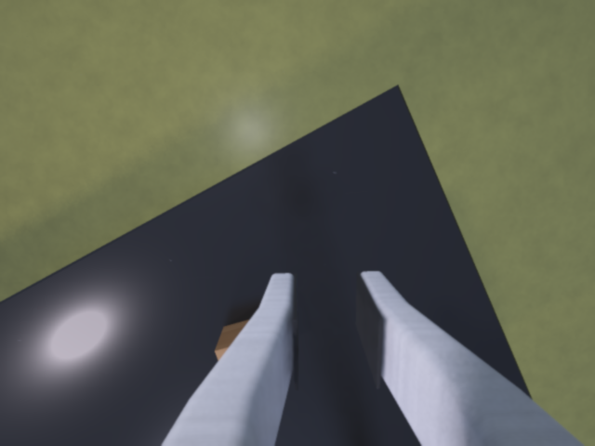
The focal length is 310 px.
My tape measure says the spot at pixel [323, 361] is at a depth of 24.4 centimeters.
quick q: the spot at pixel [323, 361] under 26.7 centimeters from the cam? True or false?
True
